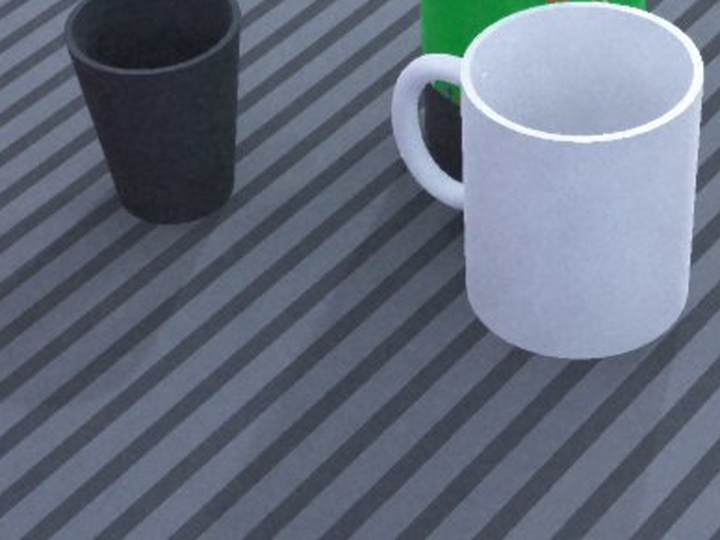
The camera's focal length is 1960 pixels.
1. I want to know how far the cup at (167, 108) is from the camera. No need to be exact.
Roughly 75 cm
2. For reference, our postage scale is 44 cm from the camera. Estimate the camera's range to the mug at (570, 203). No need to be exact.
Roughly 68 cm
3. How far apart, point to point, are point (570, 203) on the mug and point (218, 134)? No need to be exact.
Roughly 16 cm
